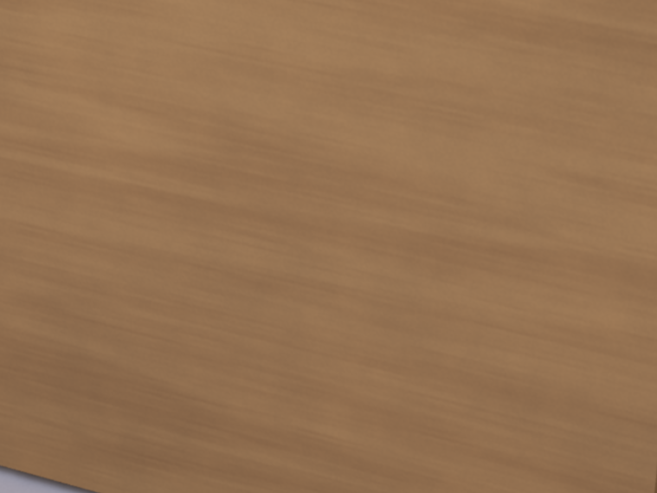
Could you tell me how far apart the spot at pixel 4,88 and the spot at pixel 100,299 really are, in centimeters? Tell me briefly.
5.8 centimetres or so.

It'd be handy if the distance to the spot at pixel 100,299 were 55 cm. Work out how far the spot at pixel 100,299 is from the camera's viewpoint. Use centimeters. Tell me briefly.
Somewhere near 57 centimetres.

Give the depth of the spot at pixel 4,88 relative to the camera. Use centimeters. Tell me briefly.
Roughly 54.9 centimetres.

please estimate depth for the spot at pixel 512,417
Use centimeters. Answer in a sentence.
It's about 53.7 centimetres away.

